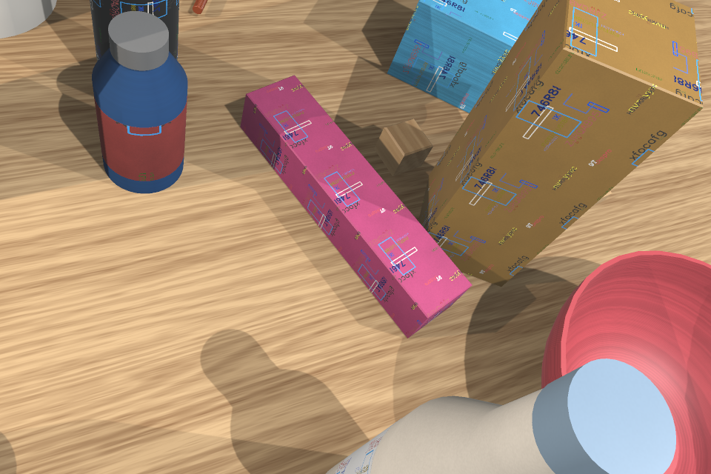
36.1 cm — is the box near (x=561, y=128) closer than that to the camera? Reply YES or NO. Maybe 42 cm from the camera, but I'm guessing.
YES
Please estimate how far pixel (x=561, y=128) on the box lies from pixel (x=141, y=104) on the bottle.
22.4 cm
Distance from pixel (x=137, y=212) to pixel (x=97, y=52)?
11 cm
